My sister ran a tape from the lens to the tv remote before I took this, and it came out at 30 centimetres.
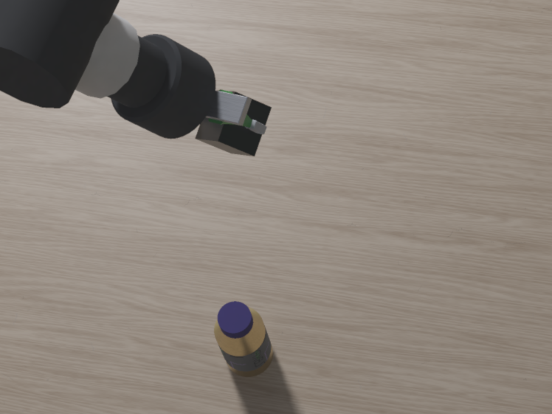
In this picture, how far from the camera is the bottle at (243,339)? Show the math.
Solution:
True size ~ 4.4 cm
Edges: (220, 347), (266, 329)
Size in the image = sqrt((266 - 220)**2 + (347 - 329)**2) = 49 px
Focal length ~ 1700 px
Depth = focal length * true size / size in the image = 1700 * 4.4 / 49 = 152.7 cm
